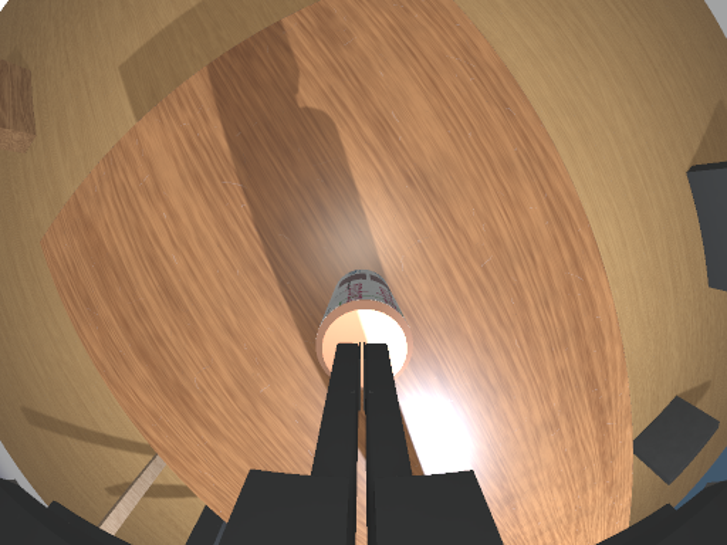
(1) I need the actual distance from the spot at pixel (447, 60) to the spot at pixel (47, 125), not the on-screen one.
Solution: 2.107 m
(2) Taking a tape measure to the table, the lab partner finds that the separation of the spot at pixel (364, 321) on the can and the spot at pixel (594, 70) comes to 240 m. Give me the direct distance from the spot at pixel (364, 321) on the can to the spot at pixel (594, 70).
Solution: I think there's been a mix-up: it looks like 1.714 m, not 240 m.
